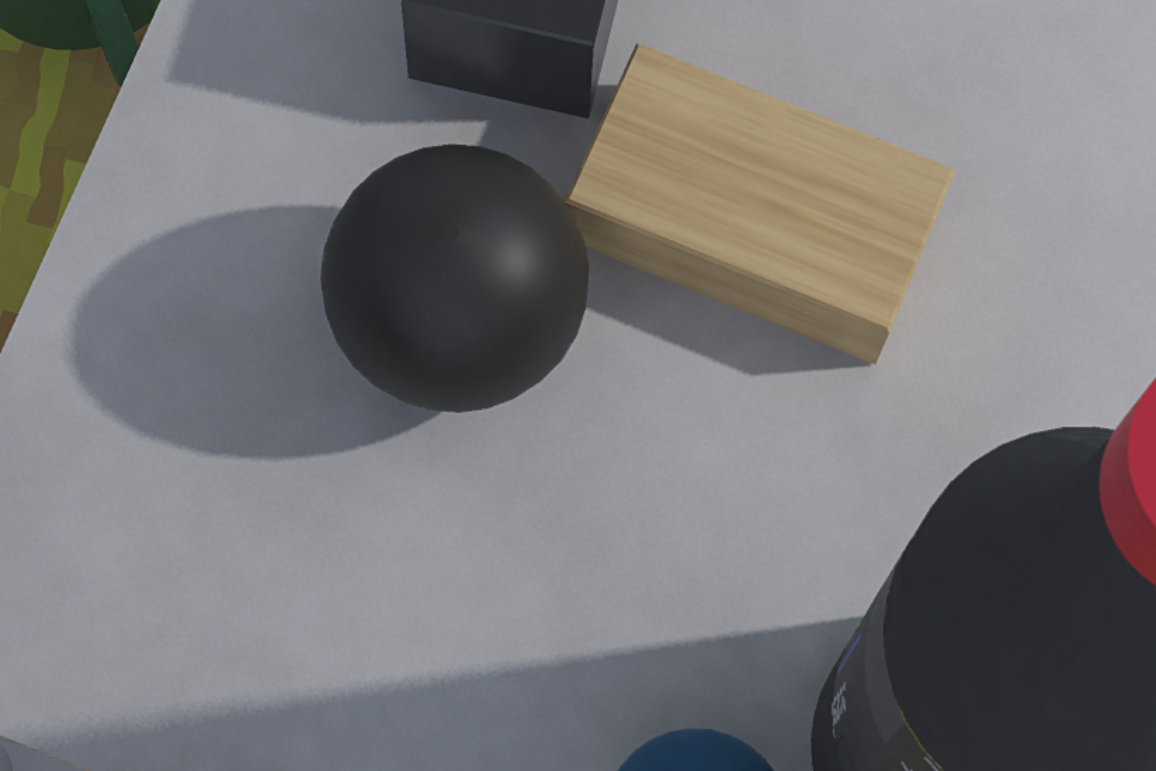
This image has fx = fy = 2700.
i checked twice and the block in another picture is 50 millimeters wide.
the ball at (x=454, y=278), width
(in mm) ~53 millimeters.
